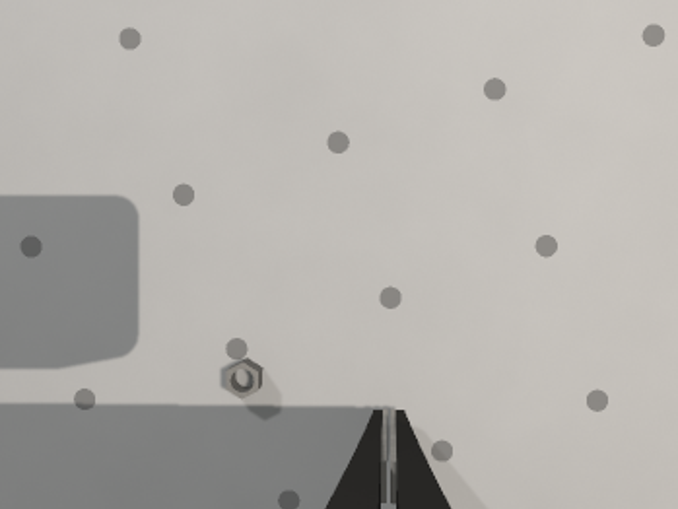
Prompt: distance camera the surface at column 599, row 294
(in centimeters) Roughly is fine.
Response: 15 cm

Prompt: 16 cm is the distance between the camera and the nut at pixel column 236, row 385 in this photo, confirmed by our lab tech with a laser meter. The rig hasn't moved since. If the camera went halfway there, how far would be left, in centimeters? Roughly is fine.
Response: 8 cm

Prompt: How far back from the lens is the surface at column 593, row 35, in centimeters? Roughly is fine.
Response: 14 cm

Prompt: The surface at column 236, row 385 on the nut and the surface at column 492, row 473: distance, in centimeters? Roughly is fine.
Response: 8 cm

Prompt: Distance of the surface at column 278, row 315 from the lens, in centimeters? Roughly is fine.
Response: 16 cm

